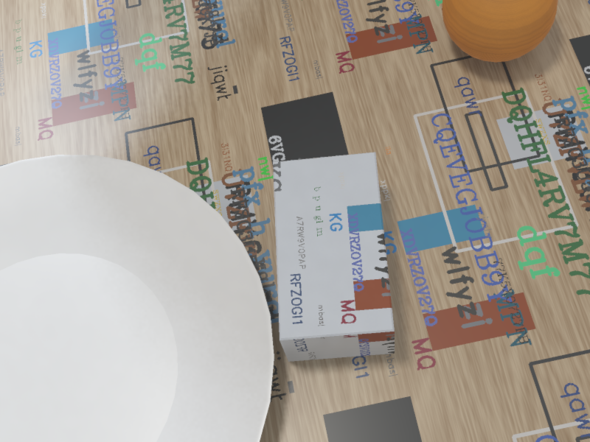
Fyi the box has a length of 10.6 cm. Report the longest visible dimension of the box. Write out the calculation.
Actual size: about 10.6 cm, as given
No estimate is needed, so the answer is 10.6 cm.
